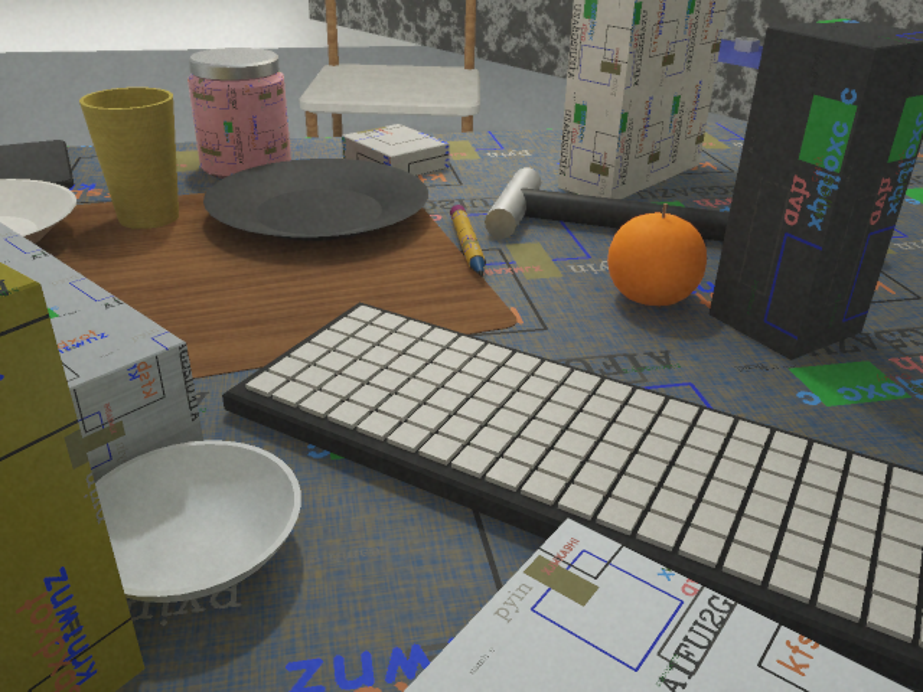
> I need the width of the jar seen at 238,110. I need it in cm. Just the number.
8.6
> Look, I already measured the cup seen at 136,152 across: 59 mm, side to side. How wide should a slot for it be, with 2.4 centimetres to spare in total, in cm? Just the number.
8.3
